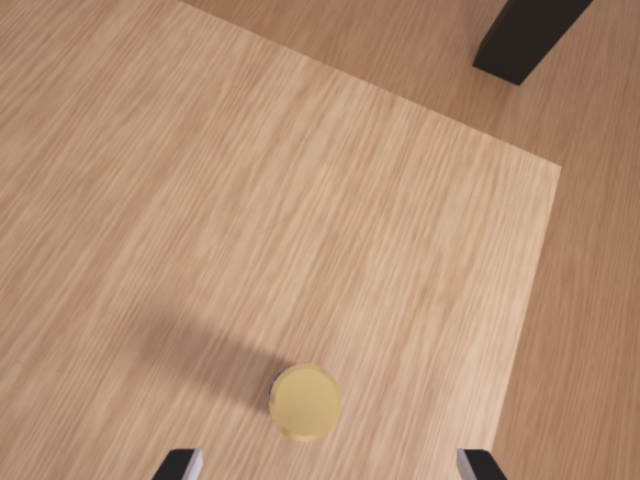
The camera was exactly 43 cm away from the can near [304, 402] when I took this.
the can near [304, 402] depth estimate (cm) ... 43
